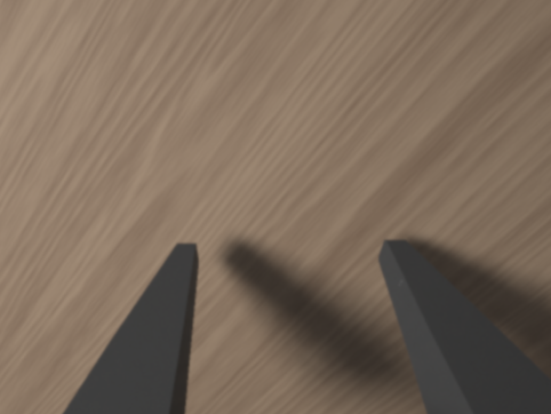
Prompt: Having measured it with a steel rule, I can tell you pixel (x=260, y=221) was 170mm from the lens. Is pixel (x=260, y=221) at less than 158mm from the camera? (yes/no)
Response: No.

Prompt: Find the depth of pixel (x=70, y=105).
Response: 155mm.

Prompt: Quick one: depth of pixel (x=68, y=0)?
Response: 141mm.

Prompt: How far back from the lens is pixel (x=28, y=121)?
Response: 158mm.

